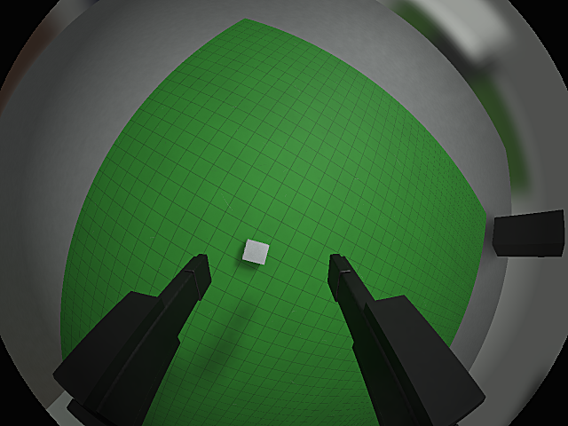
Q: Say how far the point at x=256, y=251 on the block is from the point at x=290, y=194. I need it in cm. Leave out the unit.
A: 9
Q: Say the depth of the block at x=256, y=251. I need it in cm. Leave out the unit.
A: 22
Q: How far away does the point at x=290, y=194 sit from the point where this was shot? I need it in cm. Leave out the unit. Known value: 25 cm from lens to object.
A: 25
